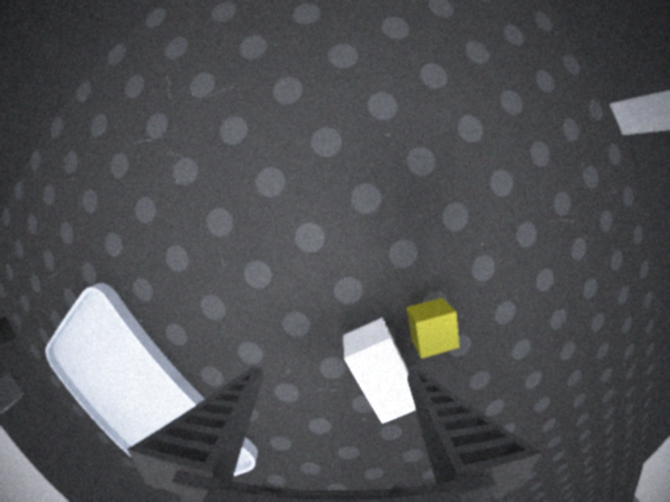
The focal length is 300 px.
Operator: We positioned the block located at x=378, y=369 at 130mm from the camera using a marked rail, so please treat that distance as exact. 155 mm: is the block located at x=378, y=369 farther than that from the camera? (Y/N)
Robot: N.
